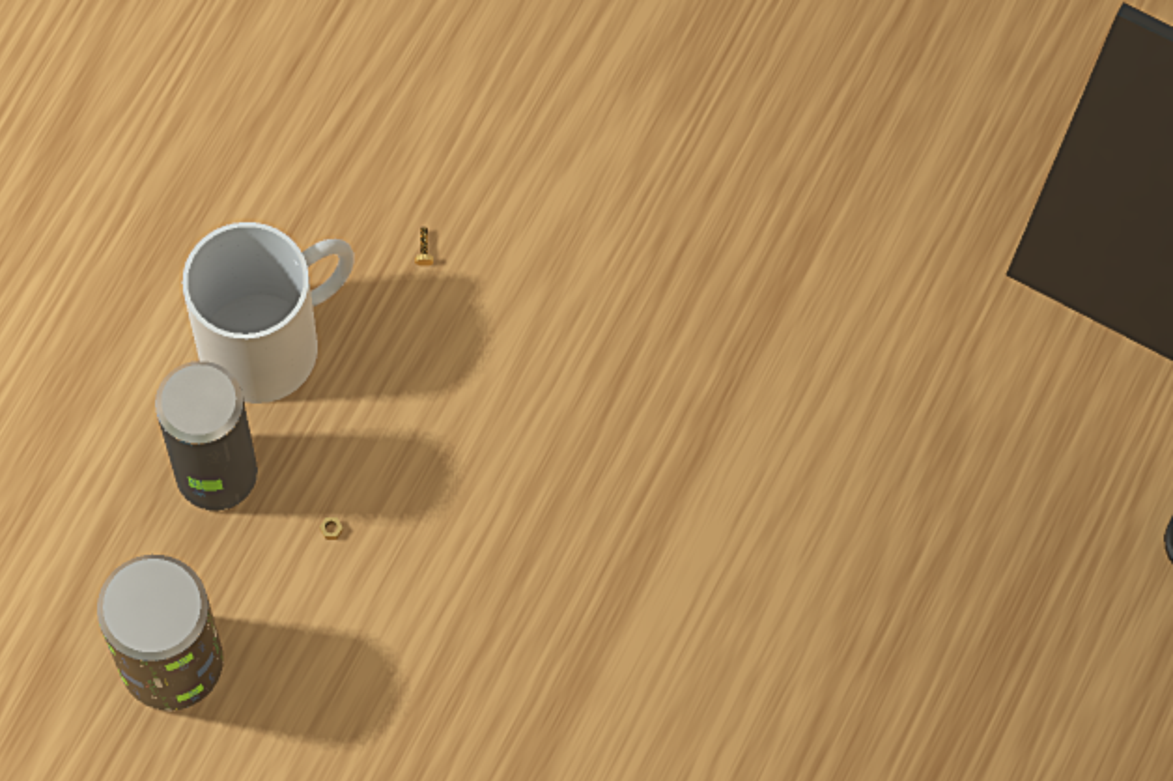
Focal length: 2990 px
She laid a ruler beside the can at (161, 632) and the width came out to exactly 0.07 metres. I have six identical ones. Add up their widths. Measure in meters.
0.42 metres.
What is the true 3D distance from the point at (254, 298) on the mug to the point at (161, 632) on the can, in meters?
About 0.32 metres.
